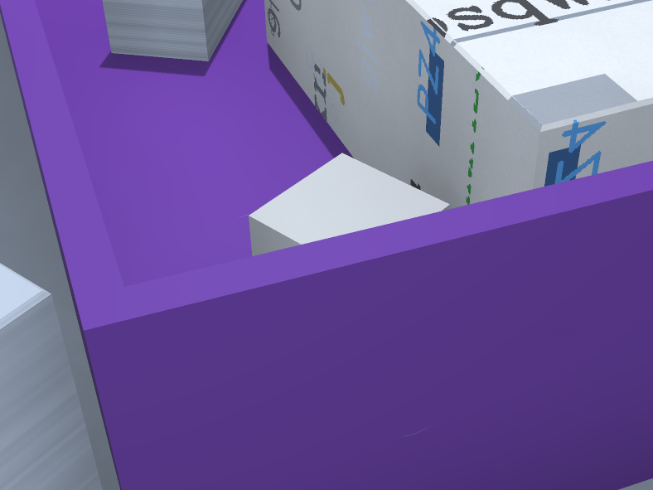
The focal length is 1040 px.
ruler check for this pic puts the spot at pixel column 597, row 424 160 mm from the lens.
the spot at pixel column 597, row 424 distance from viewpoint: 160 mm
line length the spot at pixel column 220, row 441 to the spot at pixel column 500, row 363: 40 mm
